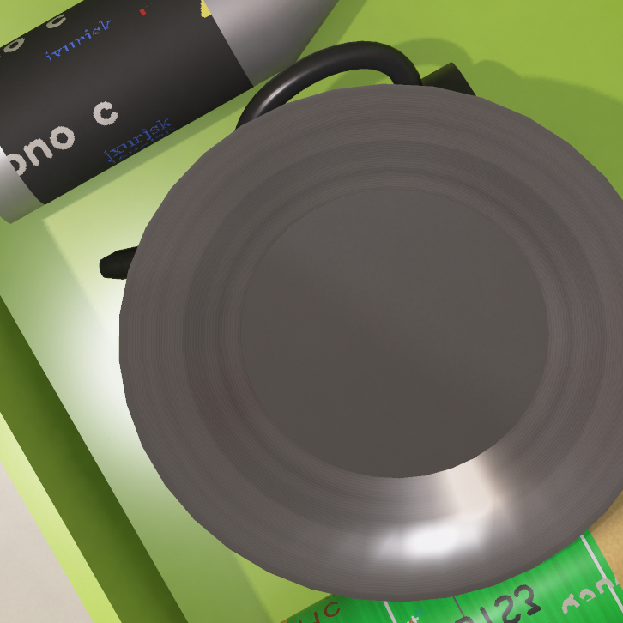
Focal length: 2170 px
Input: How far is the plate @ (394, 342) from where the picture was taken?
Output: 77.2 cm
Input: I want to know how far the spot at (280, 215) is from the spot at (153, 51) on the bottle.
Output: 8.3 cm
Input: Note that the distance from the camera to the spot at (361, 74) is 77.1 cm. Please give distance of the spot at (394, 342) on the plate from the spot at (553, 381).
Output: 5.3 cm
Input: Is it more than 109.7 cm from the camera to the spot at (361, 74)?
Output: no
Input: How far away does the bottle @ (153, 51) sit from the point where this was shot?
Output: 71.8 cm
